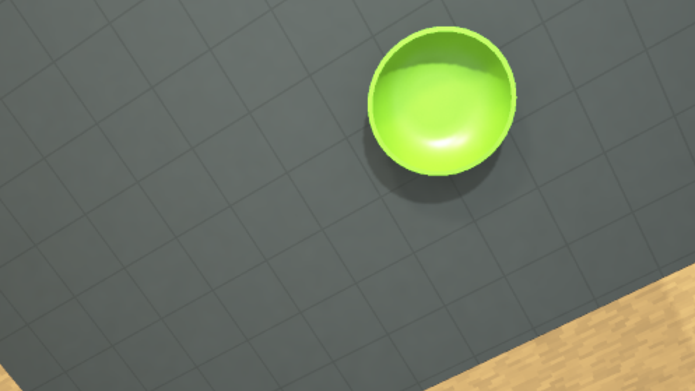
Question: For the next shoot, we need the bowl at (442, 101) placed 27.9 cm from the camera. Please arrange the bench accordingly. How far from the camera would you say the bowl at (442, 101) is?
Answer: ~37.2 cm.

